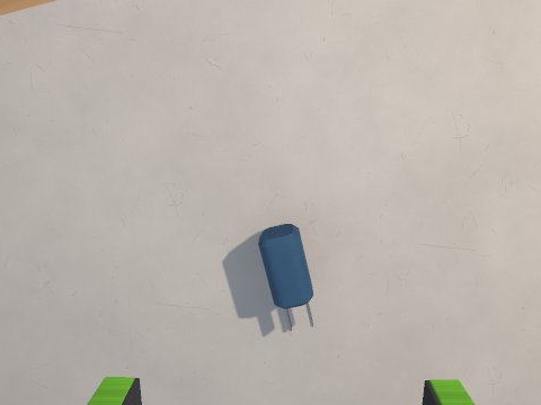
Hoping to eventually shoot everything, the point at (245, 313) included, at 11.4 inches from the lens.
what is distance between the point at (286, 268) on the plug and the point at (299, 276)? 0.3 inches
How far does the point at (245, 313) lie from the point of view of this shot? 10.3 inches
